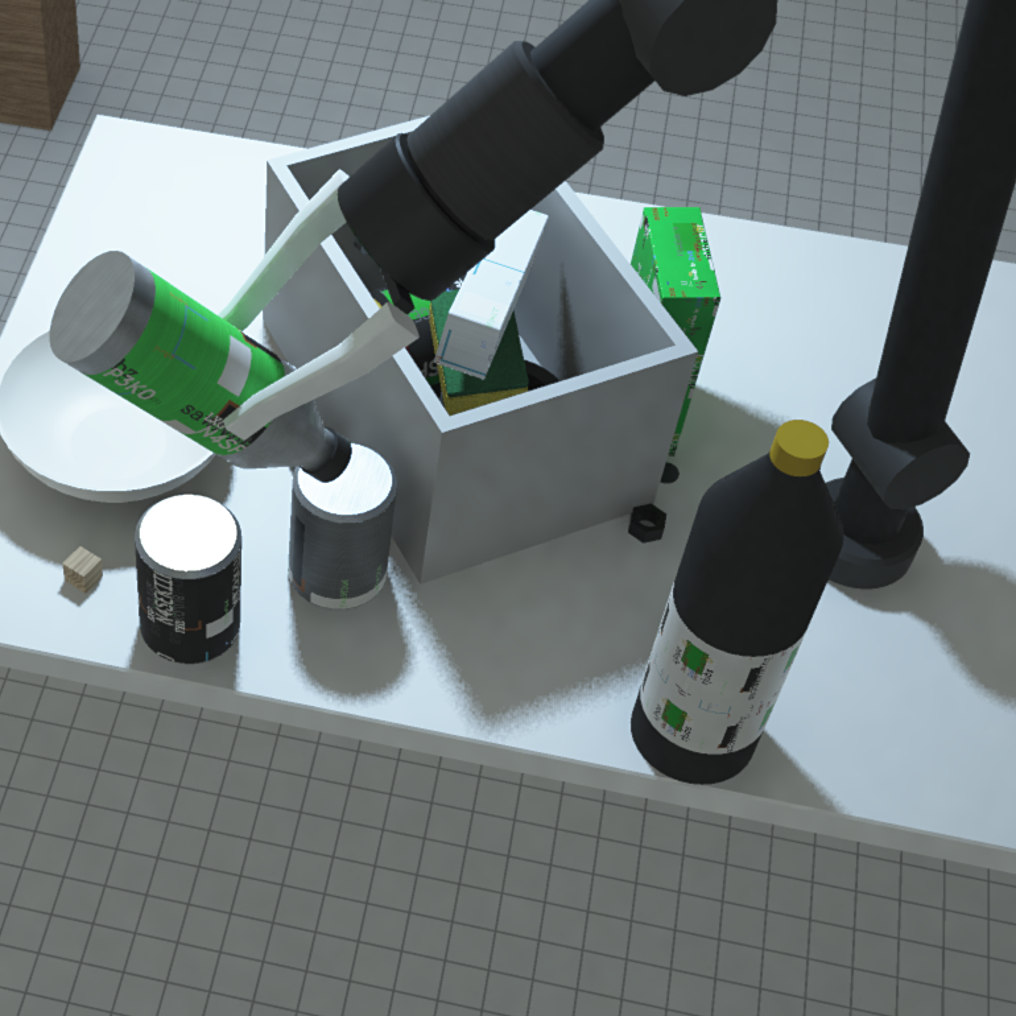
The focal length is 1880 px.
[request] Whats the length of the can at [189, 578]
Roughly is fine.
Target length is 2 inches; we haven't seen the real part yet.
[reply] Around 5 inches long.
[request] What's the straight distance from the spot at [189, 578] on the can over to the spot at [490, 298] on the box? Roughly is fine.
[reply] Around 11 inches.
